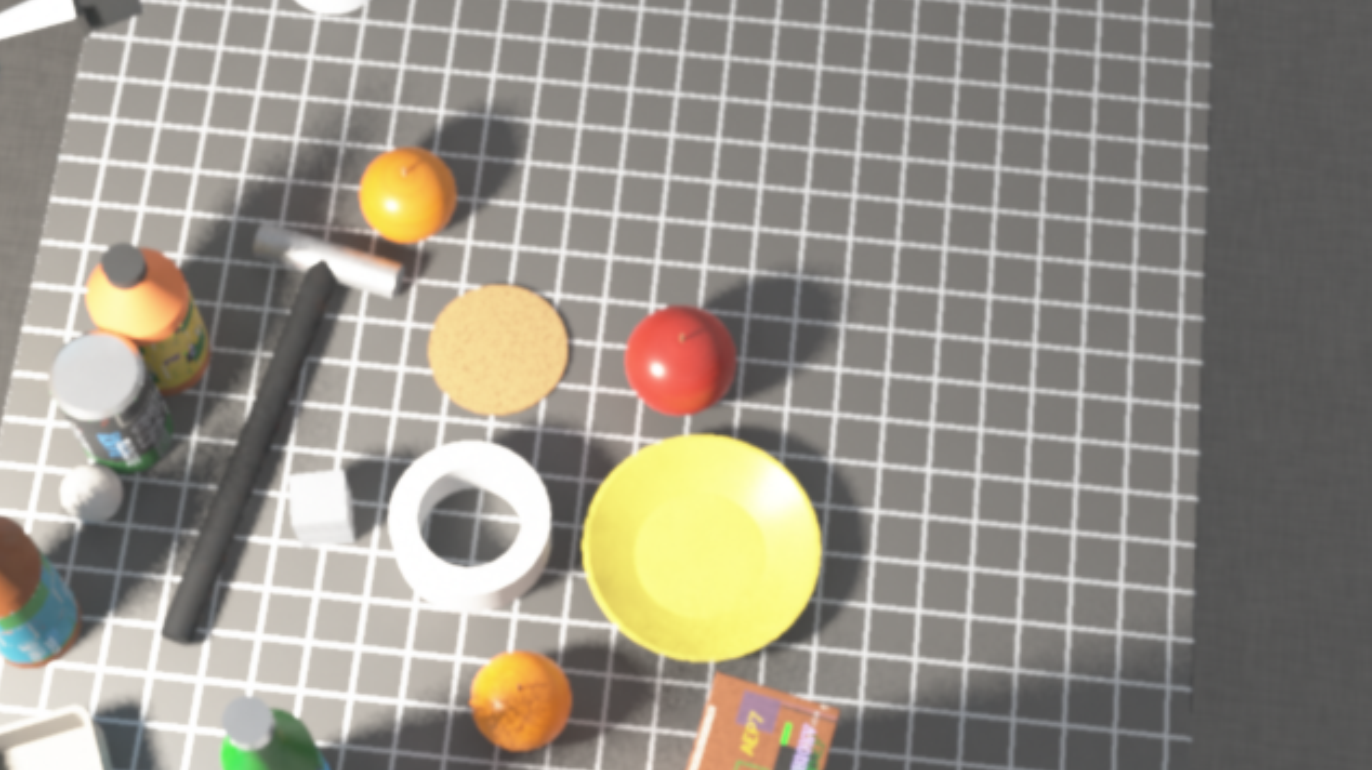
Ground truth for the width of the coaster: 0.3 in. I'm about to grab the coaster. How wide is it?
0.3 in can't be right. It looks like about 0.3 feet.
